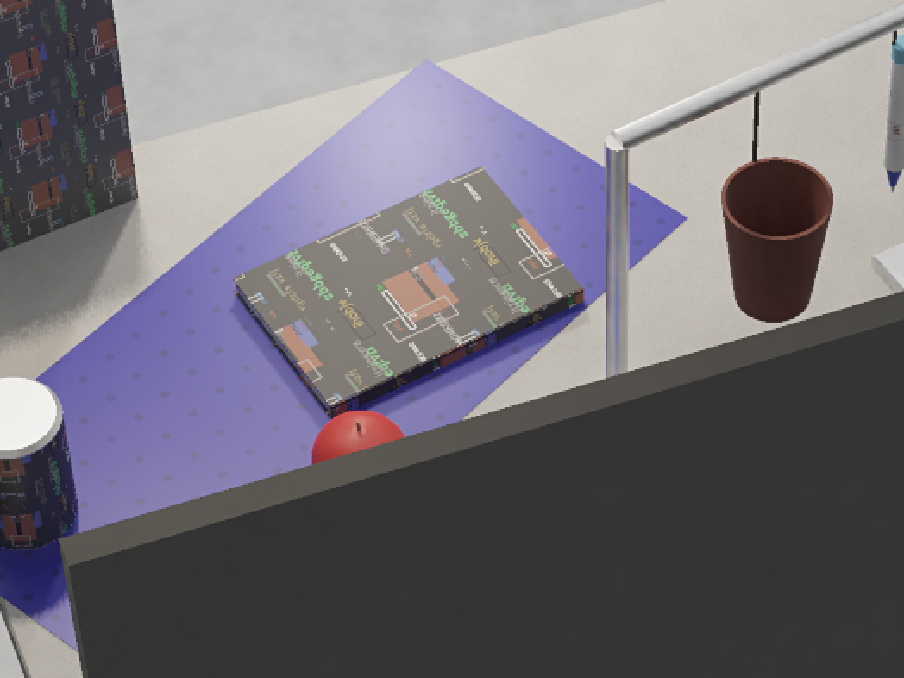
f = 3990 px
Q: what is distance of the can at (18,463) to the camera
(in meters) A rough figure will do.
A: 2.7 metres
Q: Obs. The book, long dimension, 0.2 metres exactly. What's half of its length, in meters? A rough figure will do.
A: 0.1 metres
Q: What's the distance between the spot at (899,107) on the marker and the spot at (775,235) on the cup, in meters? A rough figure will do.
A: 0.1 metres
